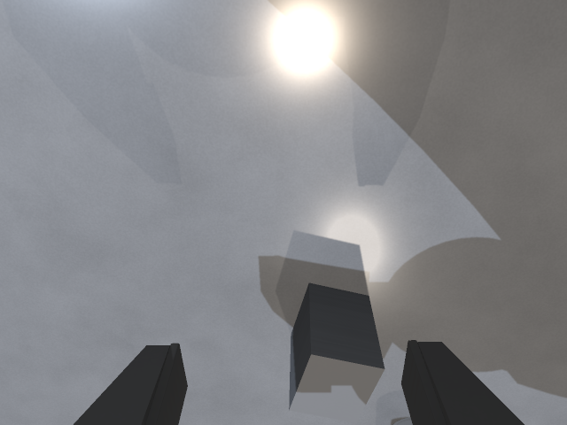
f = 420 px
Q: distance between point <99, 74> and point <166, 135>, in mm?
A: 27 millimetres.
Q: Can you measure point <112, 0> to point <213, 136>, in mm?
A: 49 millimetres.
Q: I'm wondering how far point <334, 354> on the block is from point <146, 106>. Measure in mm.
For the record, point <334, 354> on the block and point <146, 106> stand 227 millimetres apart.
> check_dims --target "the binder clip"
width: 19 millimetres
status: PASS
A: 227 millimetres.
